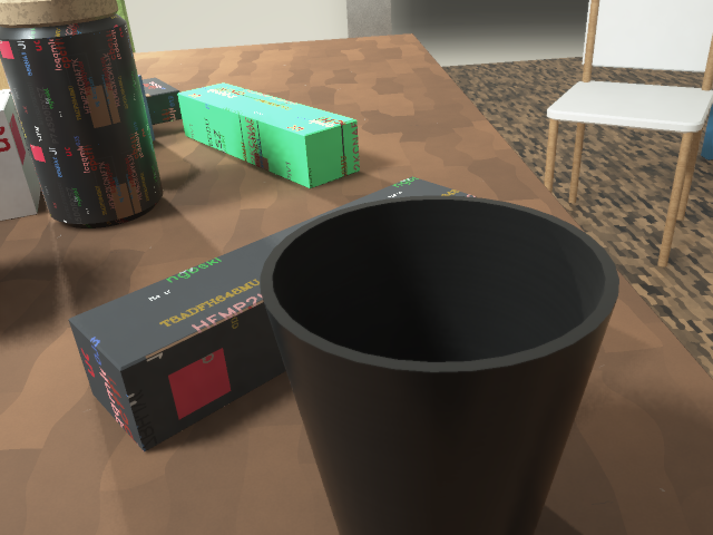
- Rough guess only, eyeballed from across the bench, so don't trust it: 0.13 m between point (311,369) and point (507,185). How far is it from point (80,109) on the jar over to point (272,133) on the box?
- 0.132 m
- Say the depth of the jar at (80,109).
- 0.367 m
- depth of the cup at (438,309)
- 0.204 m
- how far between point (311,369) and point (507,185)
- 0.324 m
